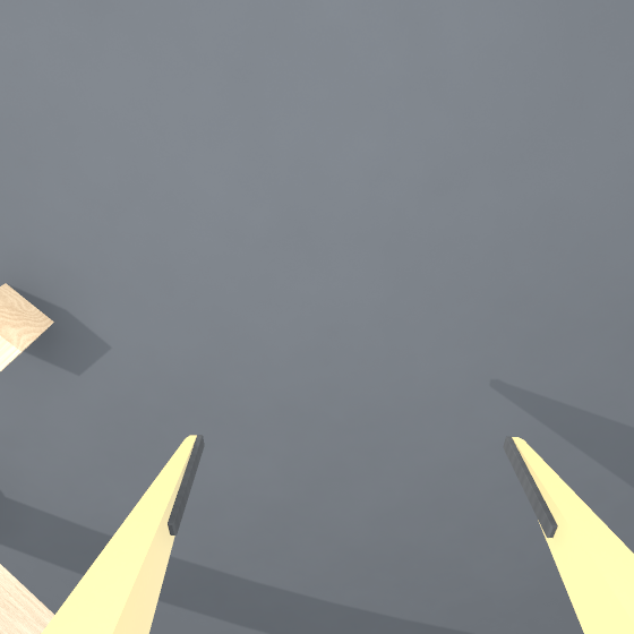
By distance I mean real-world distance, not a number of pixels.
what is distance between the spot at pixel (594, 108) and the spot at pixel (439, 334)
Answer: Approx. 13 cm.
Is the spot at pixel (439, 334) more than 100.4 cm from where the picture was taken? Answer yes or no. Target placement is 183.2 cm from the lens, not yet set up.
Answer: No.
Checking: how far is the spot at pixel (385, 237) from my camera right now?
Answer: Approx. 22.9 cm.
